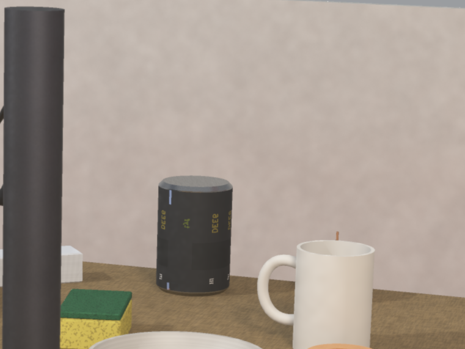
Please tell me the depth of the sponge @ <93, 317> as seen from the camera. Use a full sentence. Along the camera's viewing axis, the sponge @ <93, 317> is 1.43 m out.
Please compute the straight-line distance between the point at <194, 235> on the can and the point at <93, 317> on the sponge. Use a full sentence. Measured in 3D, the distance from the point at <194, 235> on the can to the point at <93, 317> on the sponge is 0.23 m.
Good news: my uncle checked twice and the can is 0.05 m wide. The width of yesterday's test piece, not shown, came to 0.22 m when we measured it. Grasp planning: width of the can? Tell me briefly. The width across the can works out to 0.05 m.
